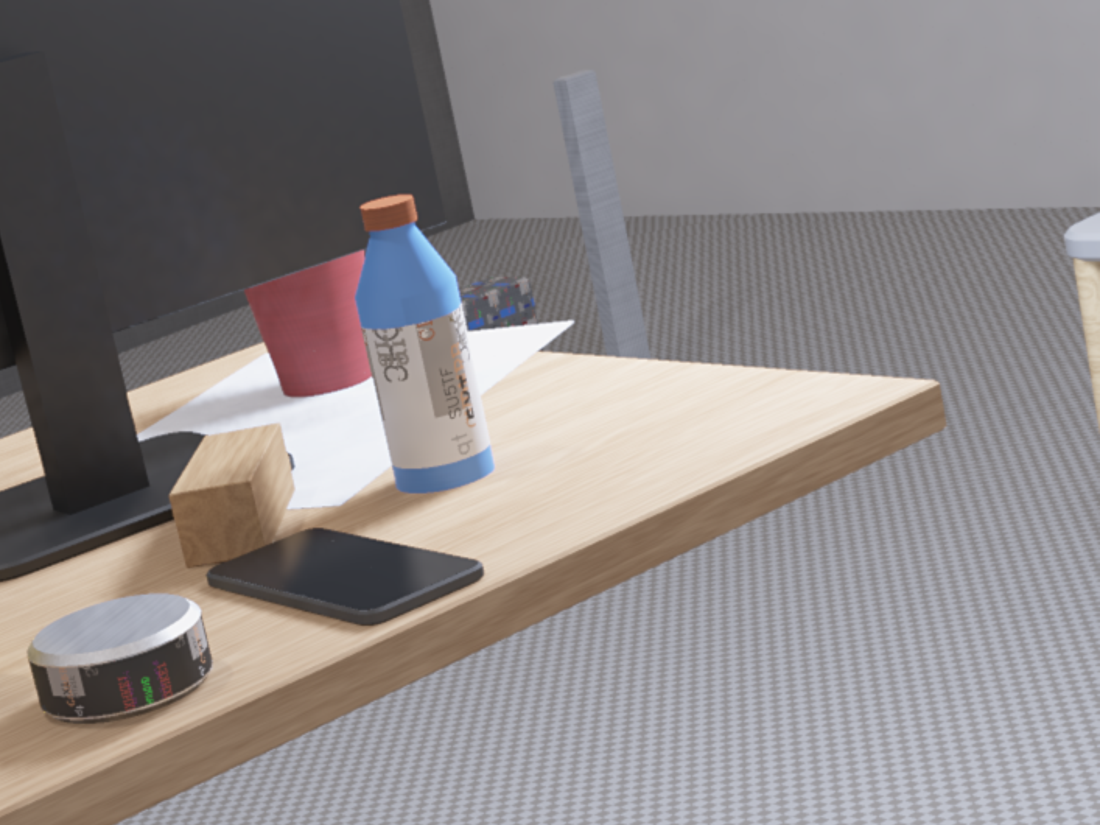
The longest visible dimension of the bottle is 17 cm.
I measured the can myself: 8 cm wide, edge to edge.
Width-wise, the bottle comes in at 5 cm.
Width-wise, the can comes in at 8 cm.
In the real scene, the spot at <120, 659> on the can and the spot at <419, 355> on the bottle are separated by 31 cm, point to point.
